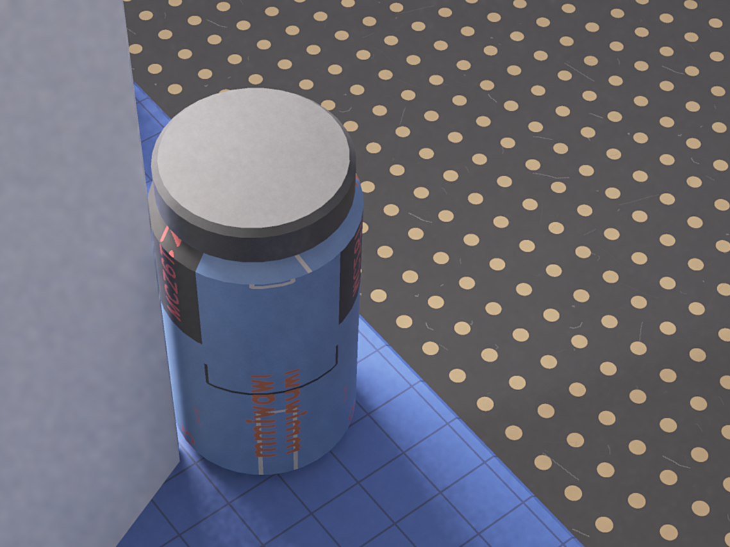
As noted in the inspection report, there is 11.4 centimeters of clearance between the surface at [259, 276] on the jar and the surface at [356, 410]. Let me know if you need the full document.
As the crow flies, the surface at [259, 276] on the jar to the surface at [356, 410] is 11.4 centimeters.
